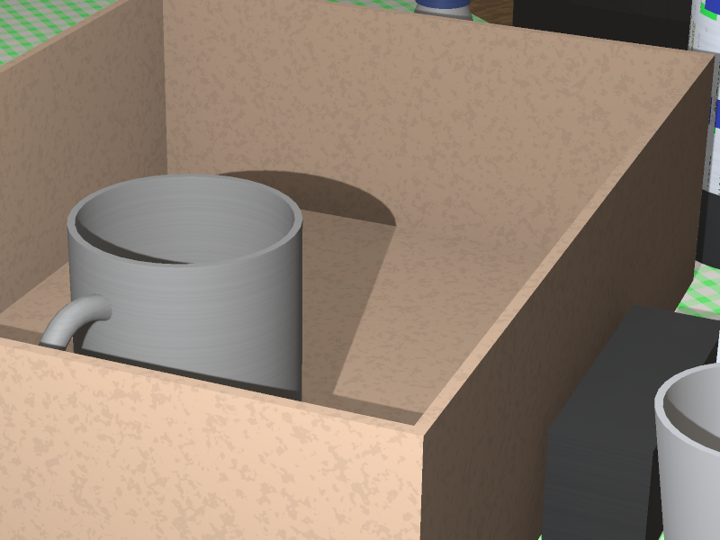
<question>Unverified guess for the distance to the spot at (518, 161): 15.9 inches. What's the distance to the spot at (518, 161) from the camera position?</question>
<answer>39.2 inches</answer>
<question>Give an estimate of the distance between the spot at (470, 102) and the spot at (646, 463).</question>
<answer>12.1 inches</answer>
